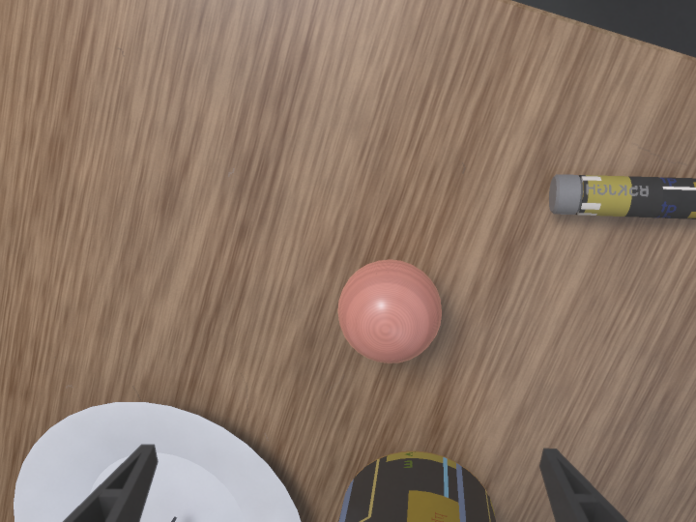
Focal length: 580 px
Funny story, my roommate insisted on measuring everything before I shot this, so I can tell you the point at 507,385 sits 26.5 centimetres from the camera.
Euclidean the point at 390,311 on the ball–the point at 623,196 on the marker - 10 centimetres
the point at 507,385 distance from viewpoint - 26.5 centimetres
